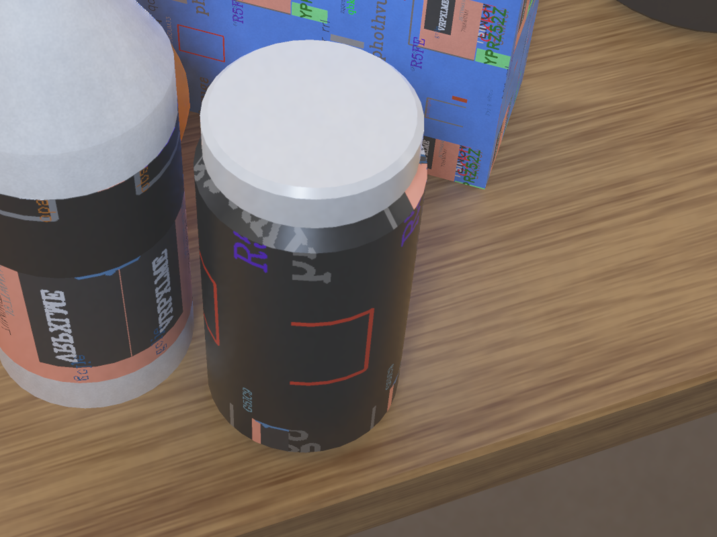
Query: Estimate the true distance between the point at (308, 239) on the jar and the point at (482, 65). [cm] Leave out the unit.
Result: 14.2
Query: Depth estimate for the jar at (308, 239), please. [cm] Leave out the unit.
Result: 33.1
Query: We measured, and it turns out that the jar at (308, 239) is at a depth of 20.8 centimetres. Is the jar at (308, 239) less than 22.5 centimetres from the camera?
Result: yes
